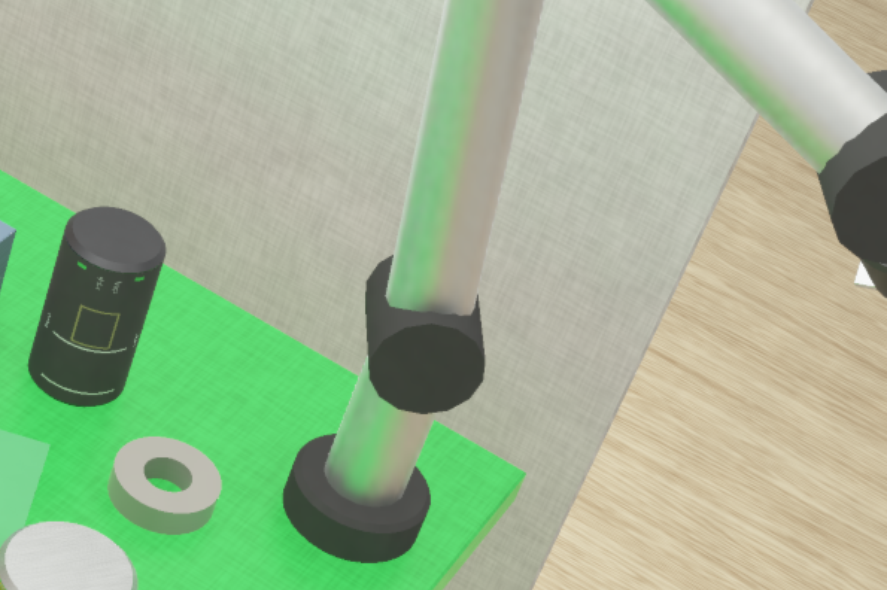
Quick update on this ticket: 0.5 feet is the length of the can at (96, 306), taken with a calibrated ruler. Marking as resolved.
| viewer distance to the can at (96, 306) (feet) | 5.9 |
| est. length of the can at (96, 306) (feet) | 0.5 |
